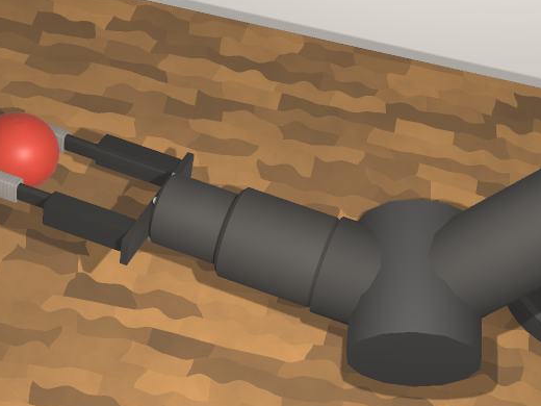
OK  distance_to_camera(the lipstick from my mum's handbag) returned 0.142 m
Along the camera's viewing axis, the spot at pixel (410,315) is 0.683 m out.
